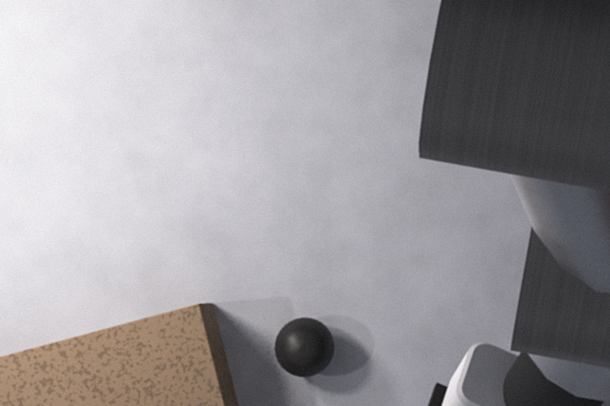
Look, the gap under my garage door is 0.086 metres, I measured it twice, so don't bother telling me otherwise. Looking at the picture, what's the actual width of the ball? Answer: ~0.04 metres
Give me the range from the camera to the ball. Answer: ~1.63 metres
